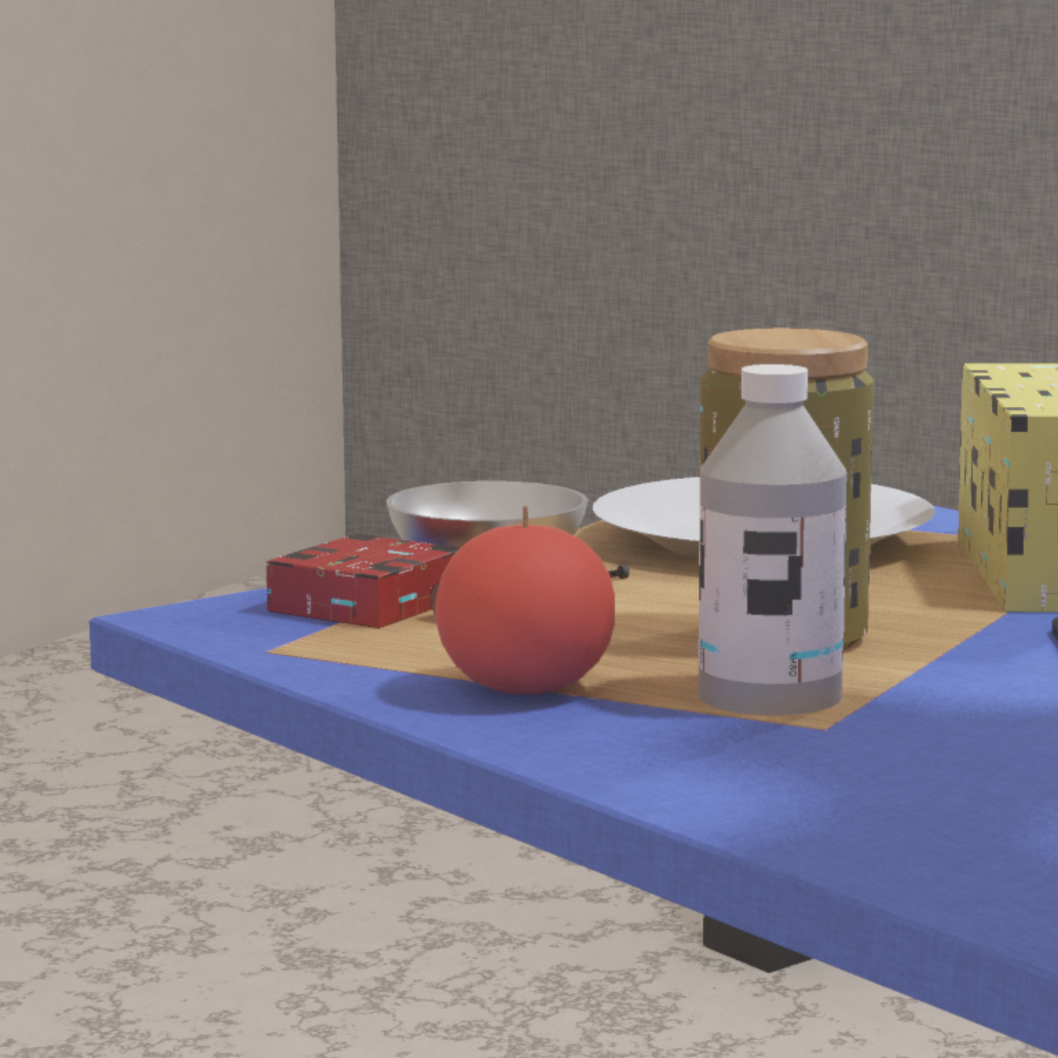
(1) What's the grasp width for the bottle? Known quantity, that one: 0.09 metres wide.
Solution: 0.09 metres
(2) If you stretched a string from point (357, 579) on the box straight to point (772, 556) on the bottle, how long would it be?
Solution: 0.36 metres
